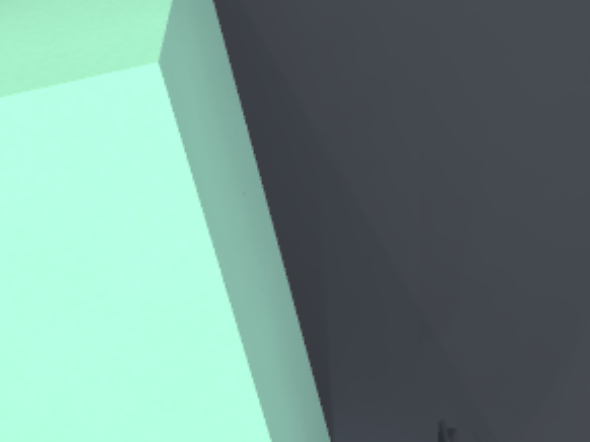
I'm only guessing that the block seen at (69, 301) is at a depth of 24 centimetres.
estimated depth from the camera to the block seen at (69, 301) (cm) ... 9
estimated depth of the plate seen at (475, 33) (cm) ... 12.6
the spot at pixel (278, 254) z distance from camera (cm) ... 13.8
